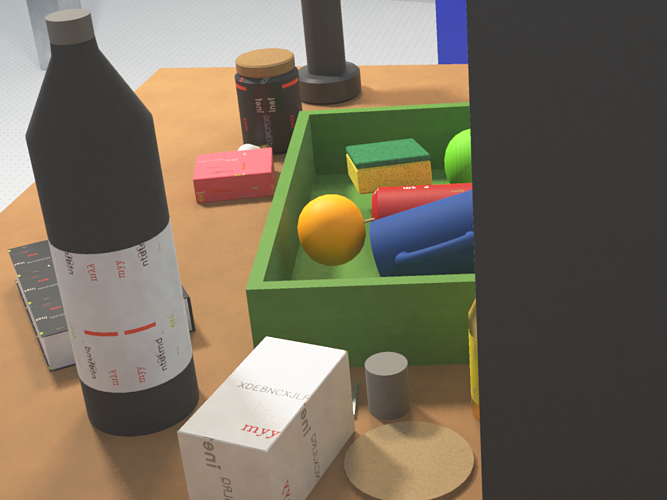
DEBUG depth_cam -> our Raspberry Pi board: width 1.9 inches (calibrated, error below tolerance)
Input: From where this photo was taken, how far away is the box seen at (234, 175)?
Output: 47.6 inches.
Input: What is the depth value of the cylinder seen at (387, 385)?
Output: 32.4 inches.
